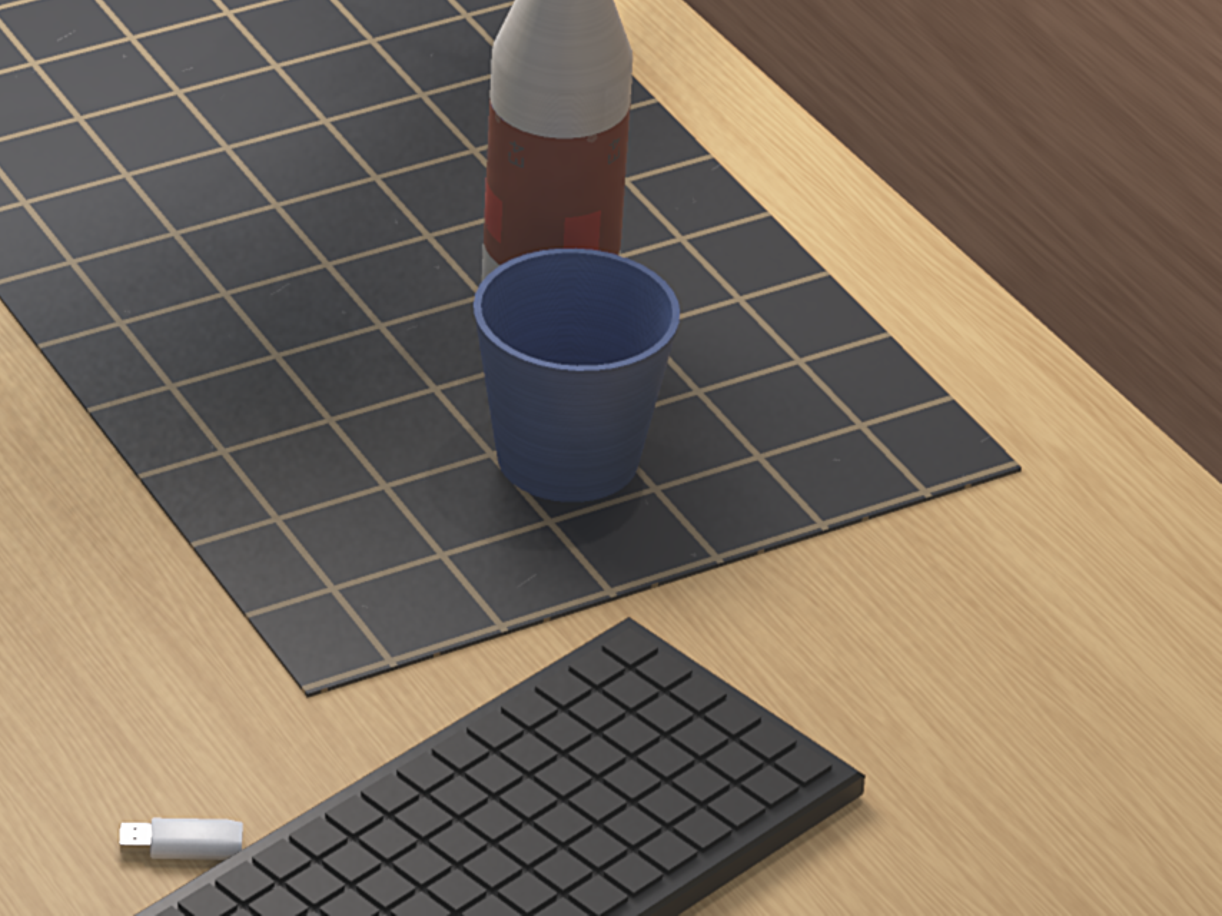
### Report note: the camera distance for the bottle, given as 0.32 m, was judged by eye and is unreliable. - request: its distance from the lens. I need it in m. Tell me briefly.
2.18 m from the camera.

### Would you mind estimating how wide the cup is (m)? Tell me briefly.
Approximately 0.08 m.

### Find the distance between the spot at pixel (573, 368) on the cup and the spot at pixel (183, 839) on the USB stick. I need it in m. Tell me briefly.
~0.27 m

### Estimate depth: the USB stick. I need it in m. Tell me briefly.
Somewhere near 2 m.

